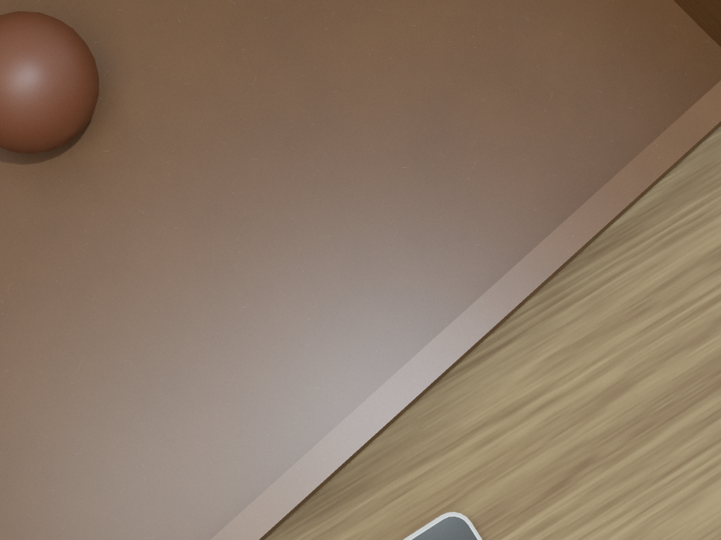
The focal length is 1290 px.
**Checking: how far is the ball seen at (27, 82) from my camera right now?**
57.2cm

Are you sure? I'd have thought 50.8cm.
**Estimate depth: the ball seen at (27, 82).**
57.2cm

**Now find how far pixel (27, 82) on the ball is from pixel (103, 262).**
9.8cm

